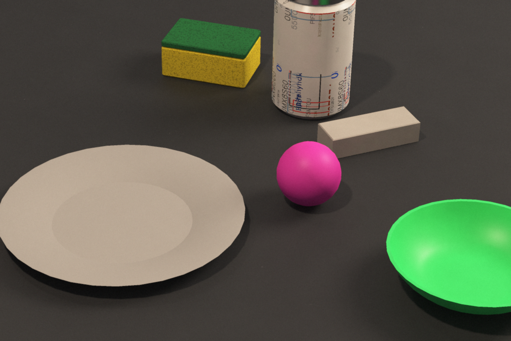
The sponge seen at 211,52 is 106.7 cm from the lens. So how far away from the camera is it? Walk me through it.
Depth = 106.7 cm (from the question)
So the depth is 106.7 cm.
